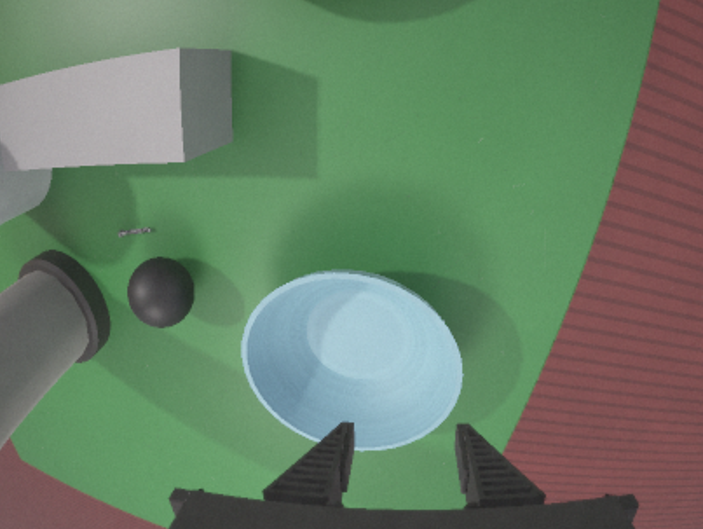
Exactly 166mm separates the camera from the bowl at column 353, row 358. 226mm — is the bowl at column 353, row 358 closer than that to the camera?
yes

